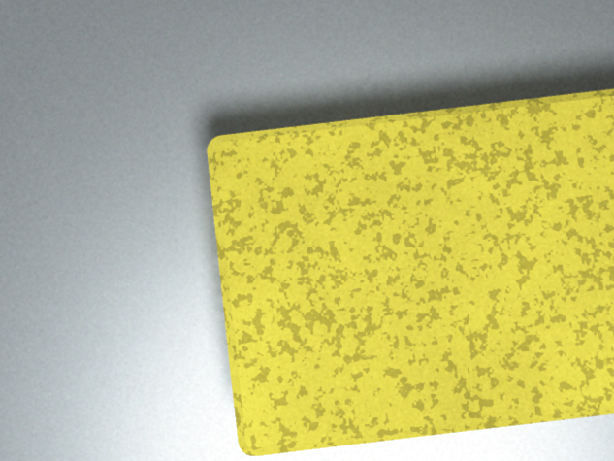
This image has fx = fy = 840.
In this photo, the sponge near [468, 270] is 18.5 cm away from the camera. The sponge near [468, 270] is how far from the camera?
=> 18.5 cm
